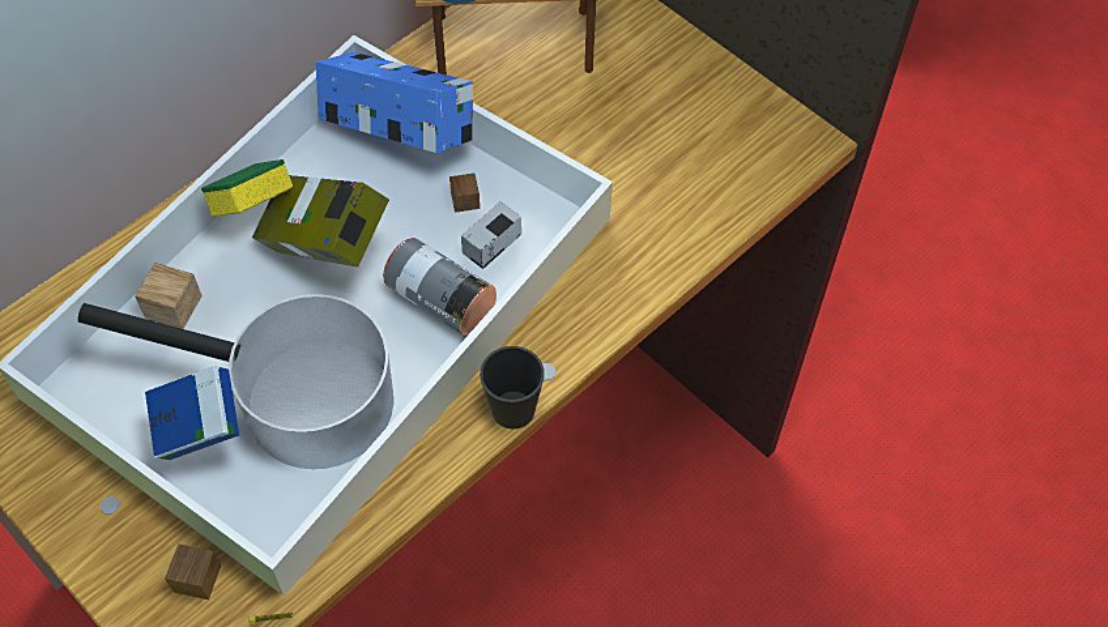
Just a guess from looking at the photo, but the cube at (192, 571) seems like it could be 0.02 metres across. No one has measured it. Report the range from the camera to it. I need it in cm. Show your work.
Actual span ≈ 4.9 cm
Edges: (169, 564), (215, 579)
Span in the image = √((215 - 169)² + (579 - 564)²) = 48 px
Focal length ≈ 1380 px
Depth = focal length × actual span / span in the image = 1380 × 4.9 / 48 = 140.9 cm
